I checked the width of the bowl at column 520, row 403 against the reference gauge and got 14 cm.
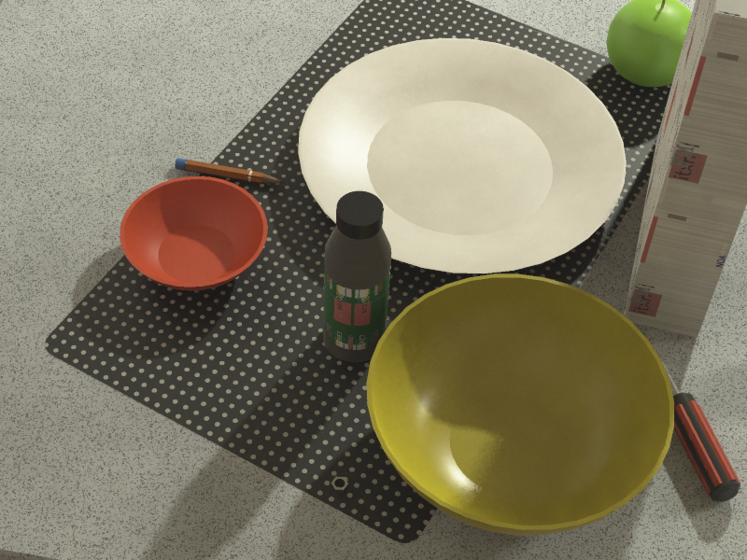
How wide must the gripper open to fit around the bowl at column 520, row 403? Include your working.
Real span = 14.0 cm (your figure)
So the width is 14.0 cm.
